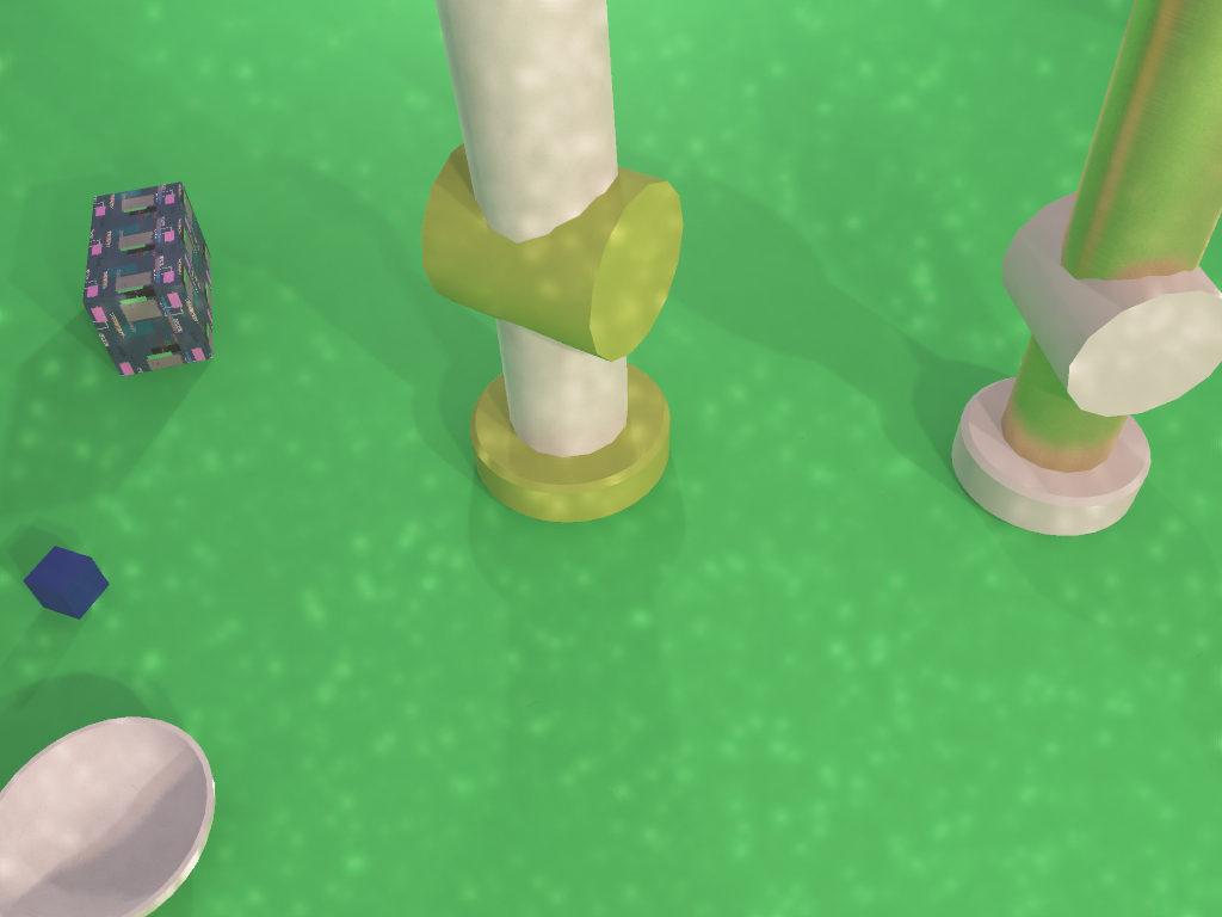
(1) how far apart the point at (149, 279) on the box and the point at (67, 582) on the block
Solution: Approx. 9.1 in
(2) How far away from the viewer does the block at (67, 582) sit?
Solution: Approx. 23.2 in
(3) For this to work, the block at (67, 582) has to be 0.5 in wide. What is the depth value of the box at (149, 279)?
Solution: Approx. 28 in
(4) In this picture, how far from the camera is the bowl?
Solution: Approx. 20.3 in
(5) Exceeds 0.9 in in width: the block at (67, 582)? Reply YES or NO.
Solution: YES
